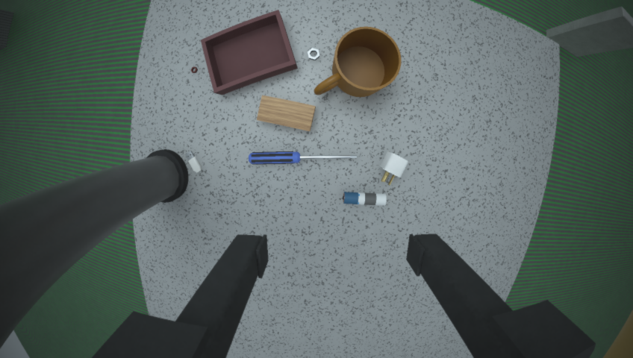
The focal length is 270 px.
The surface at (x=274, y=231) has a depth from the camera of 430 mm.
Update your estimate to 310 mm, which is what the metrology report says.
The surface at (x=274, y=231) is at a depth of 310 mm.
